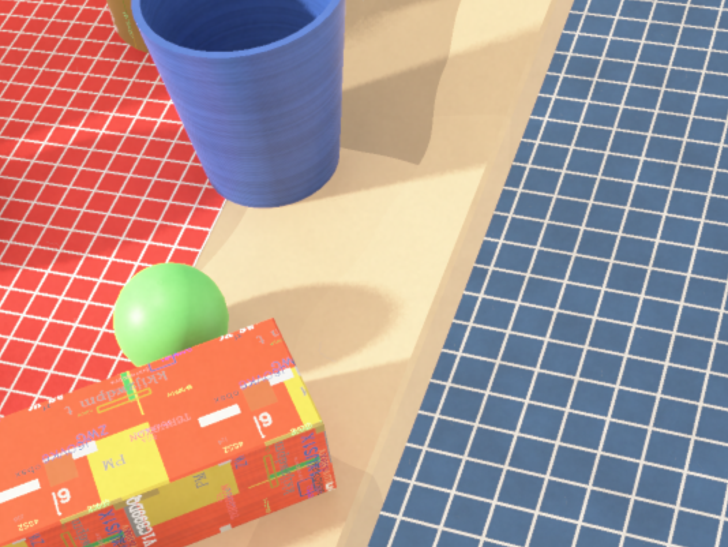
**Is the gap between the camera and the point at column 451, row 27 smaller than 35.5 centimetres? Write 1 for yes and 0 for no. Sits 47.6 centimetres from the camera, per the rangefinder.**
0

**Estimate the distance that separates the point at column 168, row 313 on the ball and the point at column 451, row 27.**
around 17.3 centimetres

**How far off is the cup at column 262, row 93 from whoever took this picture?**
around 38.1 centimetres

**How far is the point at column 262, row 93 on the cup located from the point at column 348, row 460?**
around 10.7 centimetres

